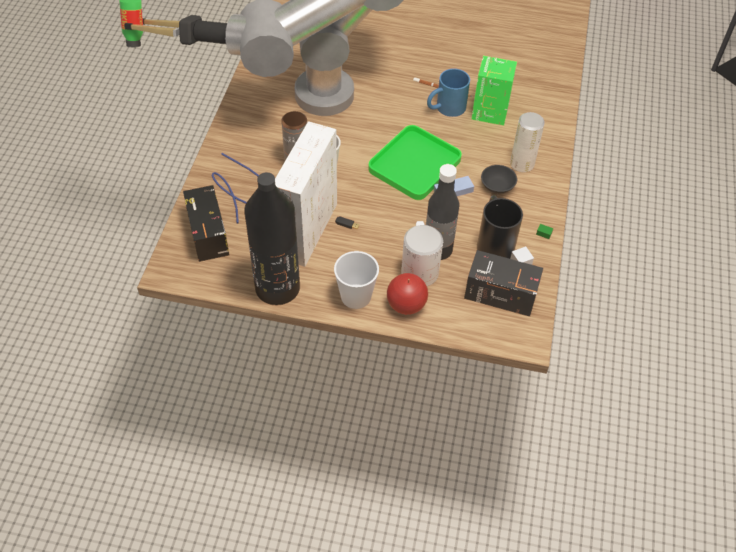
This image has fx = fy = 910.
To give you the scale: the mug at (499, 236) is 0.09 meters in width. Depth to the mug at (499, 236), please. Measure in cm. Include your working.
Real size = 9.0 cm (as stated)
Edge pixels: (481, 222), (518, 231)
Size in the image = √((518 − 481)² + (231 − 222)²) = 38 px
Distance = focal length × real size ÷ size in the image = 910 × 9.0 ÷ 38 = 215.5 cm
